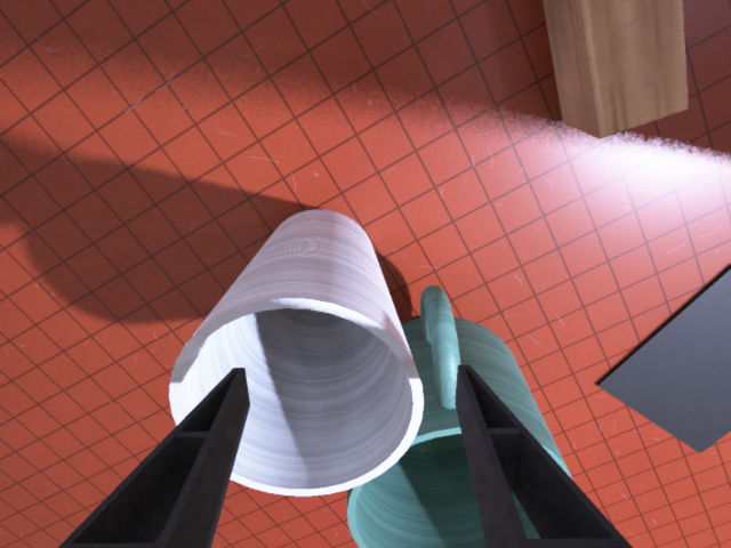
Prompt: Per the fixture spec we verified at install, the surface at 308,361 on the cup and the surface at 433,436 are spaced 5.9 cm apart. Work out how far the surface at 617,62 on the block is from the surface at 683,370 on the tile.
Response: approximately 17.8 cm

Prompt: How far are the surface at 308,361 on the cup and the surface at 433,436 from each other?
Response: 5.9 cm

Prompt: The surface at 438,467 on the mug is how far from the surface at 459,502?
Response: approximately 2.5 cm

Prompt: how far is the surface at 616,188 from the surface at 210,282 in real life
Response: approximately 19 cm

